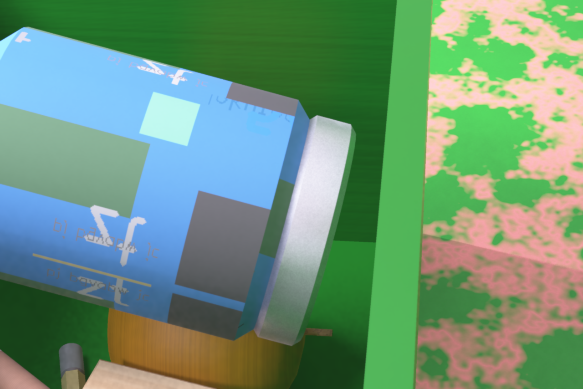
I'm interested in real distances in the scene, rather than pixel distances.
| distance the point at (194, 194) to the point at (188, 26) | 145 millimeters |
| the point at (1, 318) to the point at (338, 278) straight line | 140 millimeters |
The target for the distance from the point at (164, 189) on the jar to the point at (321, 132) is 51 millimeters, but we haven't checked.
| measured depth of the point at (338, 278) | 551 millimeters |
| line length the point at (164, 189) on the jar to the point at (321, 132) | 53 millimeters |
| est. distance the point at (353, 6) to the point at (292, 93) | 48 millimeters |
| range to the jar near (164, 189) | 376 millimeters |
